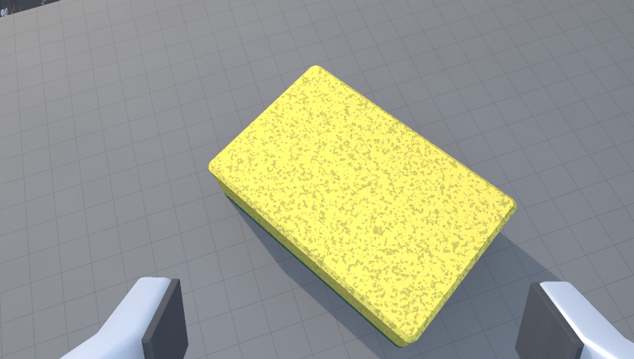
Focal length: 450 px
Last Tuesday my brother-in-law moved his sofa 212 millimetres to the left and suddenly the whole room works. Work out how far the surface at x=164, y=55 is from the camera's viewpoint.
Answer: about 264 millimetres
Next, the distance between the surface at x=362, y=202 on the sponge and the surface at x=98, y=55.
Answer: about 190 millimetres
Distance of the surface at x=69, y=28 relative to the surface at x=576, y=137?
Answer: about 299 millimetres
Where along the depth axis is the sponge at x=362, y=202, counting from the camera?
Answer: about 184 millimetres
